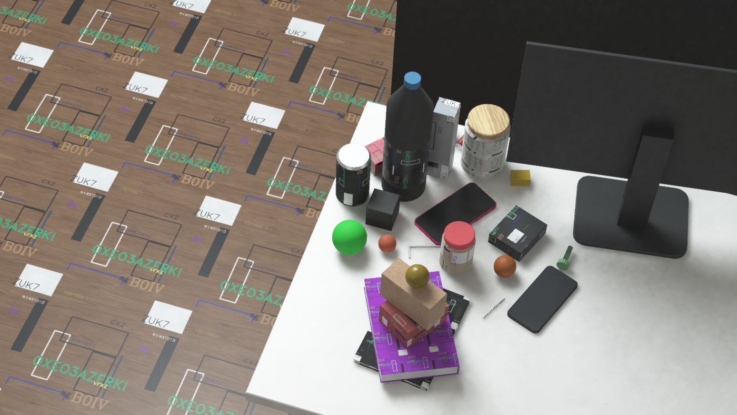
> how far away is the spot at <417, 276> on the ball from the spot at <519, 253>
Just about 0.3 m.
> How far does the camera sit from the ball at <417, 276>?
2.5 m.
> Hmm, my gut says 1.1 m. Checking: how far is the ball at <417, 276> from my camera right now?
Its depth is about 2.5 m.
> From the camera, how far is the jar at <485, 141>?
Roughly 2.7 m from the viewpoint.
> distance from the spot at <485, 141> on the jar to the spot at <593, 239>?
Looks like 0.3 m.
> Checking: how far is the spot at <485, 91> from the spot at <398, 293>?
~0.8 m
